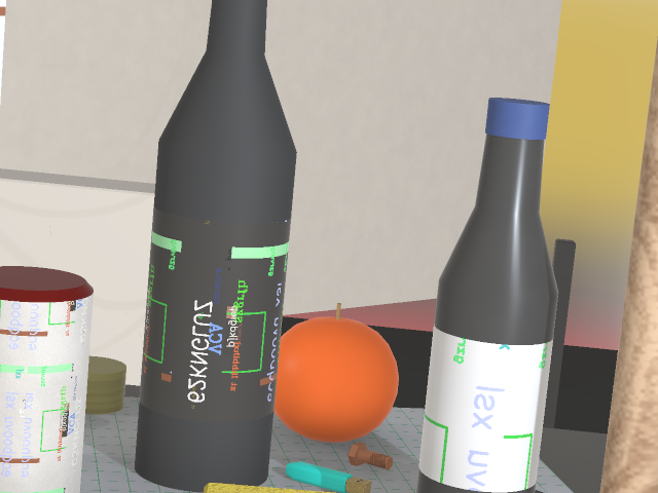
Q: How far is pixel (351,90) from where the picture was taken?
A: 546 cm
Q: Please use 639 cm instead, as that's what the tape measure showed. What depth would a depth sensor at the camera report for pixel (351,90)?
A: 639 cm
